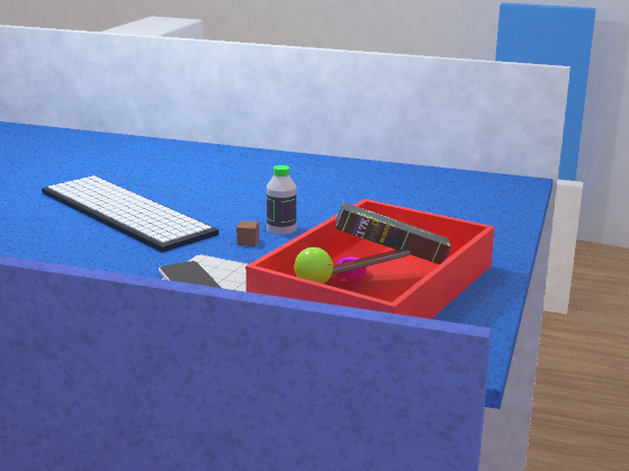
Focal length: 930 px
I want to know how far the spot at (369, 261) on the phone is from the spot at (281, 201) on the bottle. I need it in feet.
1 ft.
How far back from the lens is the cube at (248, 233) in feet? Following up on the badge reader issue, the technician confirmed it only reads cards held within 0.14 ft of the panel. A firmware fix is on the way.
5.6 ft.
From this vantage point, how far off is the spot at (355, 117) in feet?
7.3 ft.
